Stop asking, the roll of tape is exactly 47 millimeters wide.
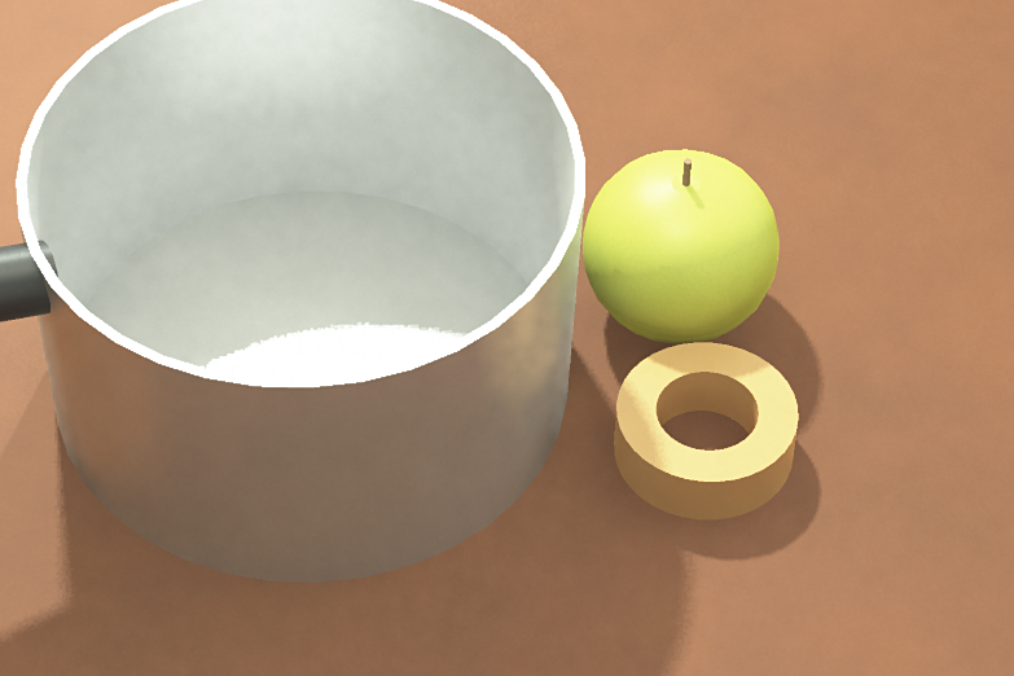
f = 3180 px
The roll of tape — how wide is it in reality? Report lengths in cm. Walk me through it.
Real size ≈ 4.7 cm (given)
No estimate is needed, so the answer is 4.7 cm.
